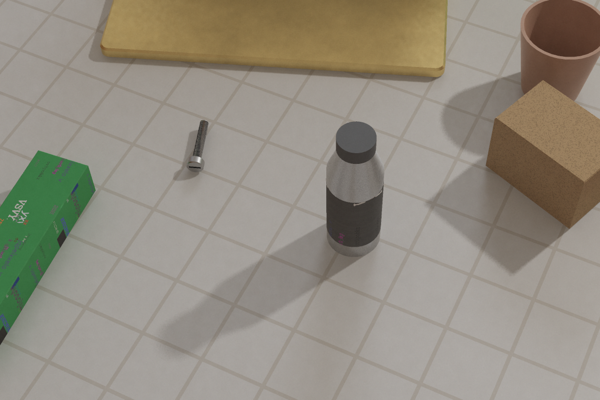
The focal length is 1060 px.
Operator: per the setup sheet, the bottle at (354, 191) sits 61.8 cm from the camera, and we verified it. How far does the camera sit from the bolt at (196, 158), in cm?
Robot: 71 cm
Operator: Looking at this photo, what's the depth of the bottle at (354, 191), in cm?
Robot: 61.8 cm
